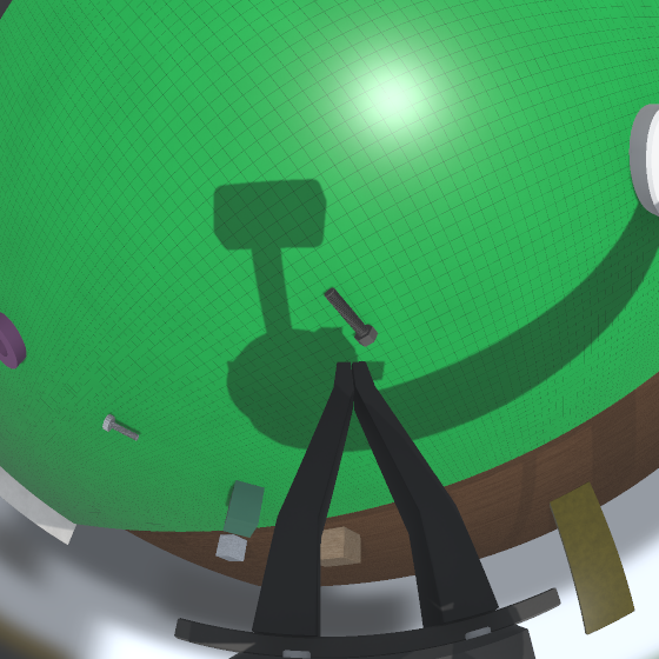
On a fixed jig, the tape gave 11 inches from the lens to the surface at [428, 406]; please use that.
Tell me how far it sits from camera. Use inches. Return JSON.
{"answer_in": 11}
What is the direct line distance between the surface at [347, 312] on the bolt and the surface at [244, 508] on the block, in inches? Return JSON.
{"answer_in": 12.1}
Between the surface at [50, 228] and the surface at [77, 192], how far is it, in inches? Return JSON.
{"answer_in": 2.2}
